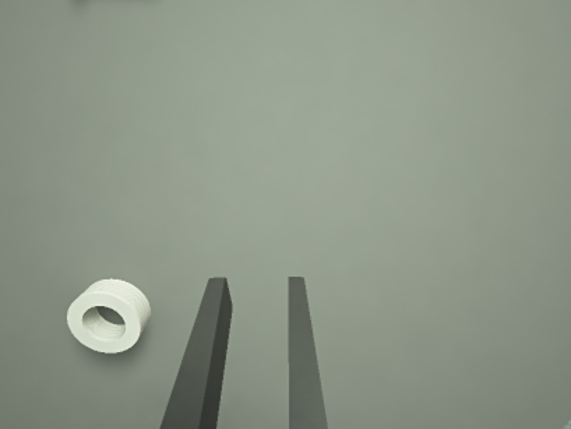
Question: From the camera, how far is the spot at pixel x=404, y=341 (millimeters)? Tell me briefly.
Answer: Somewhere near 272 millimetres.

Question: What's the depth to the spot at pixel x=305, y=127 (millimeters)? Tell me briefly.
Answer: 215 millimetres from the camera.

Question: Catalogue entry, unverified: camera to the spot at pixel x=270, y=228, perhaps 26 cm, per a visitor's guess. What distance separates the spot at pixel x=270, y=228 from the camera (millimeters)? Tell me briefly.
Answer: Roughly 240 millimetres.

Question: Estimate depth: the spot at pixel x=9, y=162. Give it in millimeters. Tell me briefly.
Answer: Depth: 229 millimetres.

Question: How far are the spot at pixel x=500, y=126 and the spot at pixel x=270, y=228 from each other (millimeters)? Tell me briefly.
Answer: Close to 167 millimetres.

